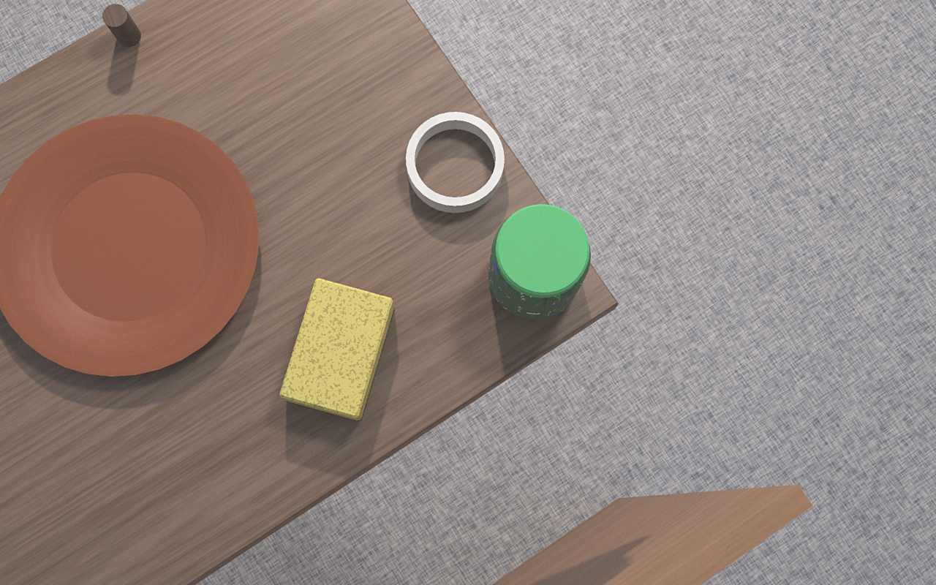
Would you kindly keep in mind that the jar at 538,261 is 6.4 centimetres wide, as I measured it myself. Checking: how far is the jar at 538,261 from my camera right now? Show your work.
Actual size = 6.4 cm (your figure)
Opposite edges: (493, 239), (581, 283)
Apparent size = sqrt((581 - 493)^2 + (283 - 239)^2) = 98 px
Focal length: about 1050 px
Distance from the camera = focal length * actual size / apparent size = 1050 * 6.4 / 98 = 68.6 cm
